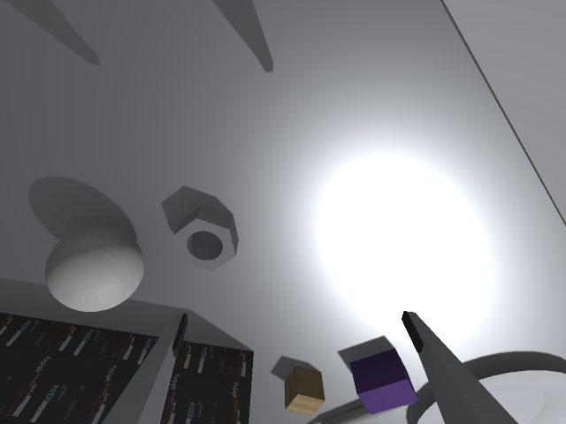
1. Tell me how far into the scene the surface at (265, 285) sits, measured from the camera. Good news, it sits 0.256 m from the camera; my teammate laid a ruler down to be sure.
0.256 m.
